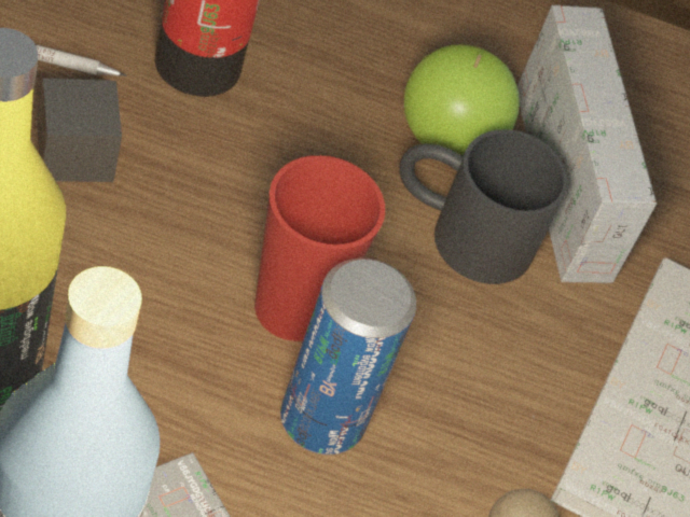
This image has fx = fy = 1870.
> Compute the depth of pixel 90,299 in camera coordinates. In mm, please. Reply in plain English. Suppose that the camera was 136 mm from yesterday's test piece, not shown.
That's 779 mm.
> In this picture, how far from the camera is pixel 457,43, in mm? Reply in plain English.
Close to 1343 mm.
